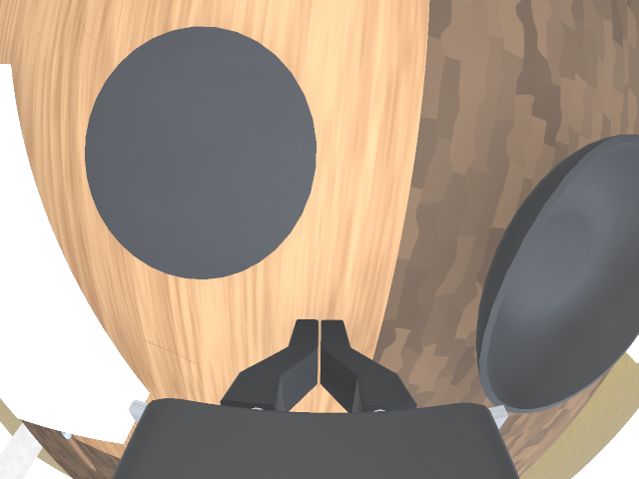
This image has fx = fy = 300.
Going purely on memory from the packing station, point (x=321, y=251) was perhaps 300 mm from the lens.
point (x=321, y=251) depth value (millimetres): 114
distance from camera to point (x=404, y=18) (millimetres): 83
